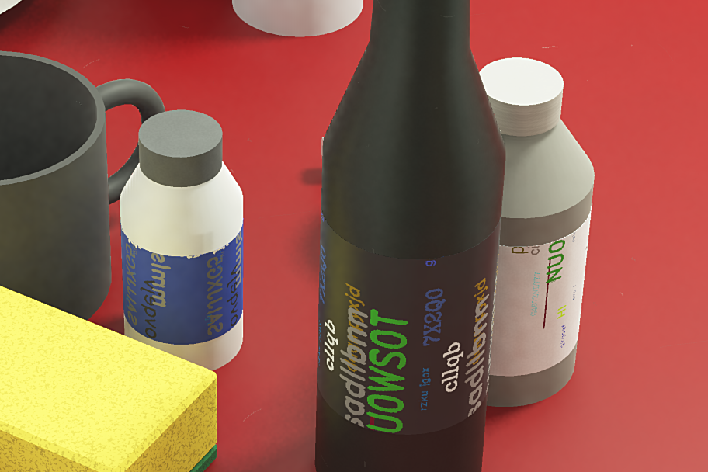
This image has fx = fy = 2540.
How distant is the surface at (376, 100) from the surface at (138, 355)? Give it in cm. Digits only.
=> 15.1
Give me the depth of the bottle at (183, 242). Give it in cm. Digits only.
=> 91
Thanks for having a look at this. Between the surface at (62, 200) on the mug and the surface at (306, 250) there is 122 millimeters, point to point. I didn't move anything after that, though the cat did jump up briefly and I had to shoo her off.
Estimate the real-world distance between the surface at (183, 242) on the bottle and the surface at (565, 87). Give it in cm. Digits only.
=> 26.2
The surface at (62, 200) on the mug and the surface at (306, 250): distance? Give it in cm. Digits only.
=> 12.2
